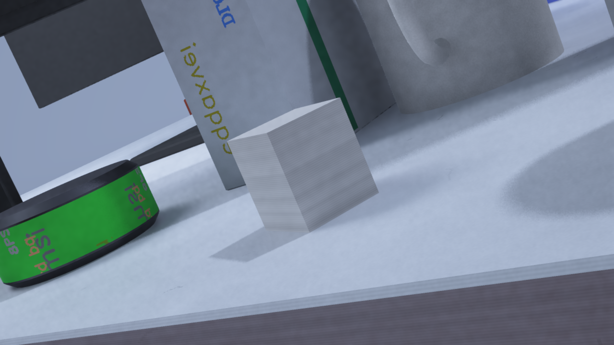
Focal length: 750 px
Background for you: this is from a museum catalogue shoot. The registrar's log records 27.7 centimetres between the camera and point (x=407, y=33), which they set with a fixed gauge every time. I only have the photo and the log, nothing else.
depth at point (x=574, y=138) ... 18.5 centimetres
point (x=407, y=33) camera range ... 27.7 centimetres
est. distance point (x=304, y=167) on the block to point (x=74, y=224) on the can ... 12.7 centimetres
